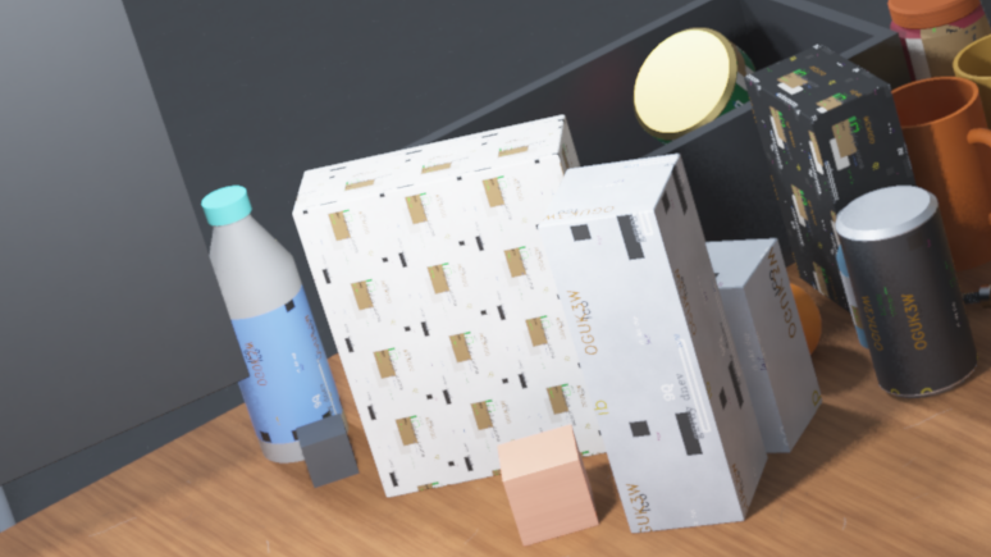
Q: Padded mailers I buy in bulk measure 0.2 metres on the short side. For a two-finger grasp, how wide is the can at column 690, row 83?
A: 0.09 metres
